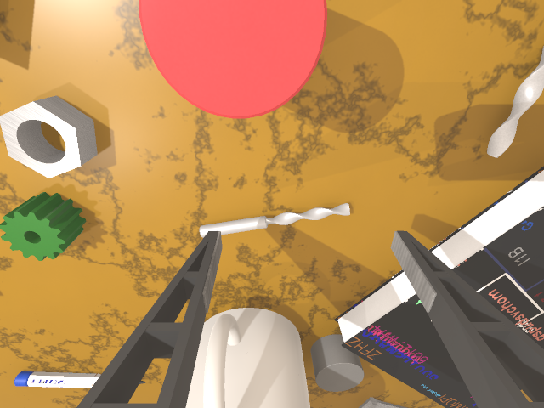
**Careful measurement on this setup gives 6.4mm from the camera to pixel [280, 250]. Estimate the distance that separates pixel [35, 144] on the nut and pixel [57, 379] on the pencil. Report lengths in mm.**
approx. 205mm

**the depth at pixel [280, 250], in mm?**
That 6.4mm doesn't fit this picture. I'd estimate 193mm.

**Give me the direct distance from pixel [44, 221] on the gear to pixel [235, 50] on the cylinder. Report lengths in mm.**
approx. 142mm

